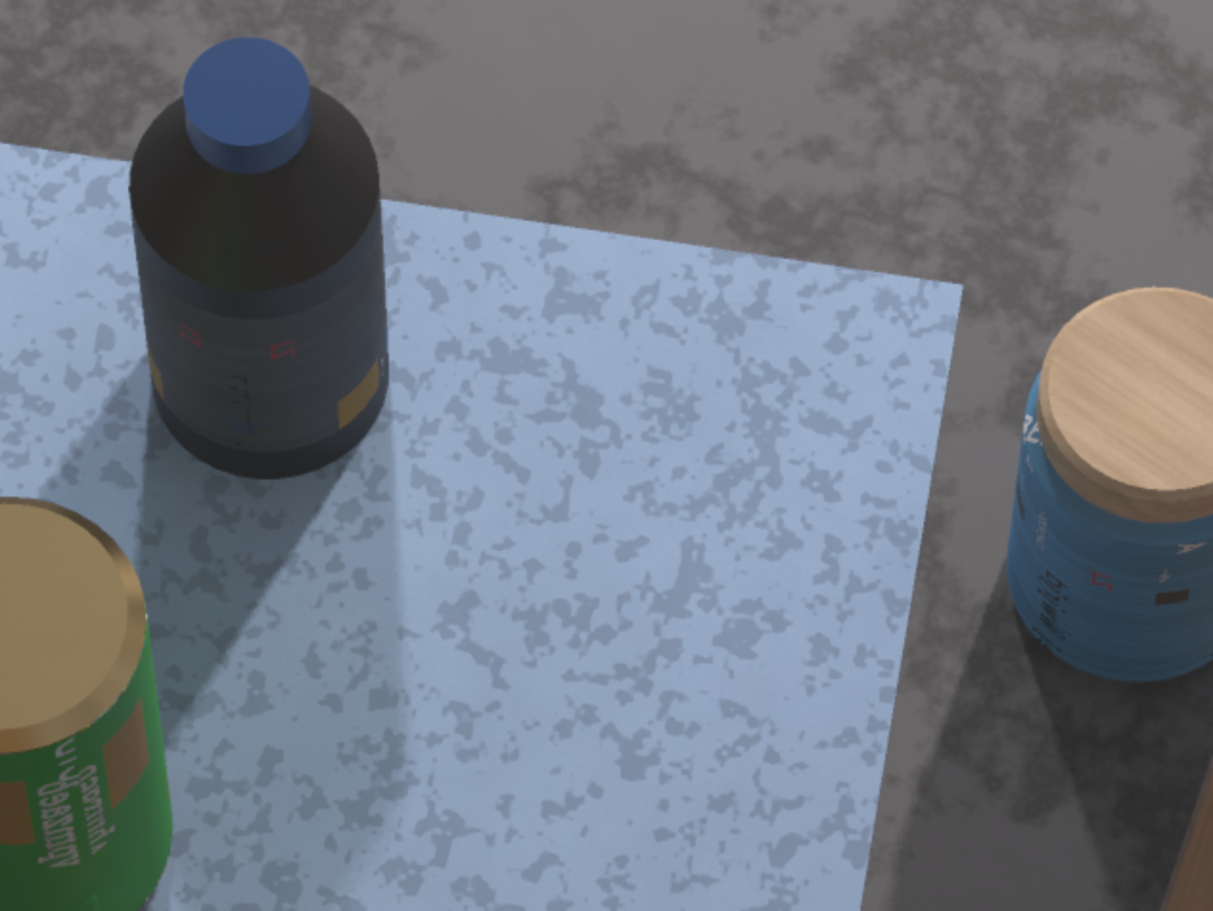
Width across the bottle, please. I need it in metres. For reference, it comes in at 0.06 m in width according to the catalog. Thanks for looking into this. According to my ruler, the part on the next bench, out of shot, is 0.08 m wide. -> 0.06 m
